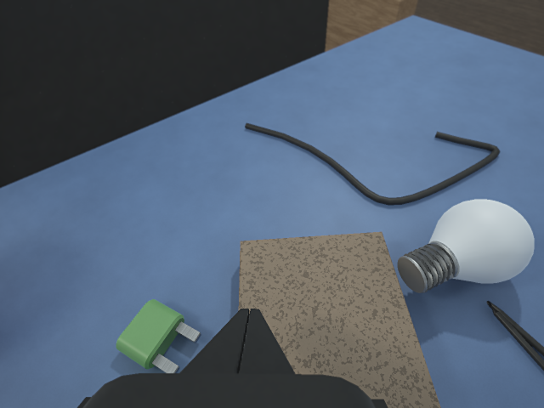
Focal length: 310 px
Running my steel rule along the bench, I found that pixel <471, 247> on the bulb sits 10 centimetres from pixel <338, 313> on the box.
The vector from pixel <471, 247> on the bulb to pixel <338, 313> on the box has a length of 10 centimetres.
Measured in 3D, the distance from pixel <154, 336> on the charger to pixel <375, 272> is 16 centimetres.
